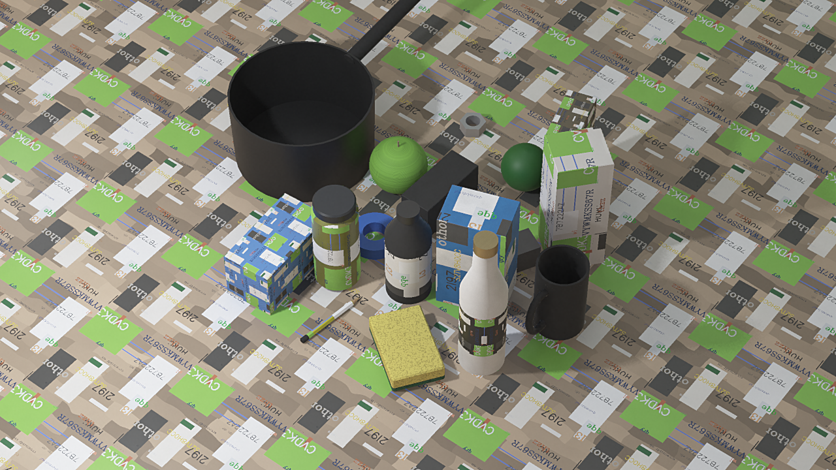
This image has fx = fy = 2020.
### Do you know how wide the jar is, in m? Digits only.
0.06

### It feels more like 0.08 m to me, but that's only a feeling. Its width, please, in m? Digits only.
0.06

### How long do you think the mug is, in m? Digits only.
0.12

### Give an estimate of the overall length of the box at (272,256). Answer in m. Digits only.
0.14

